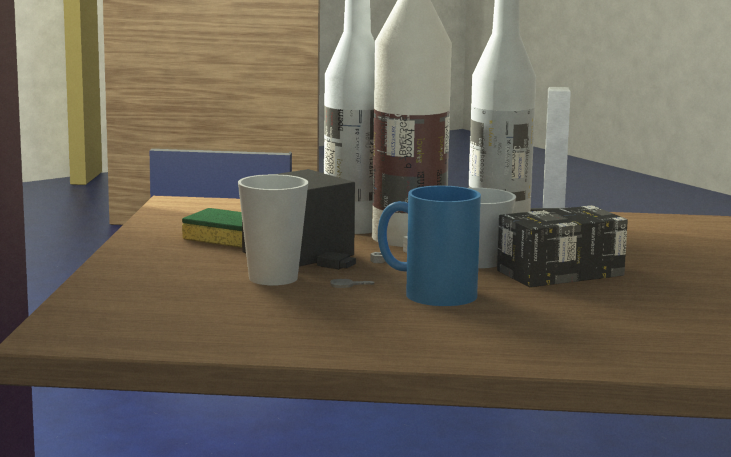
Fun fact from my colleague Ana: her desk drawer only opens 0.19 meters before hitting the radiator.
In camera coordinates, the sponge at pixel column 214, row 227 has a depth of 1.69 meters.
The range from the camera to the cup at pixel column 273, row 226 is 1.51 meters.
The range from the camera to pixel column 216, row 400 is 2.94 meters.
